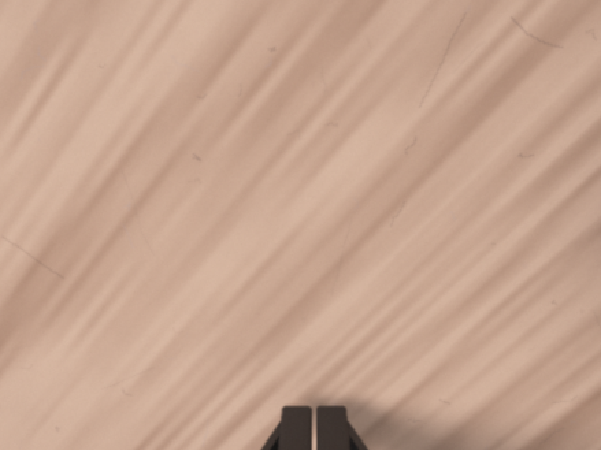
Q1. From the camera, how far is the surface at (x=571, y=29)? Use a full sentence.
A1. Relative to the camera, the surface at (x=571, y=29) sits at a depth of 10.6 centimetres.

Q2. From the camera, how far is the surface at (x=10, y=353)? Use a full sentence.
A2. The camera is separated from the surface at (x=10, y=353) by 13.3 centimetres.

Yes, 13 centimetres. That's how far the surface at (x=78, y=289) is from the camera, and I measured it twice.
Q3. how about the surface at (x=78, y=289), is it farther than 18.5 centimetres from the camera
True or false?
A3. False

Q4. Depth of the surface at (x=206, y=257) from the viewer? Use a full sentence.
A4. Relative to the camera, the surface at (x=206, y=257) sits at a depth of 12.6 centimetres.

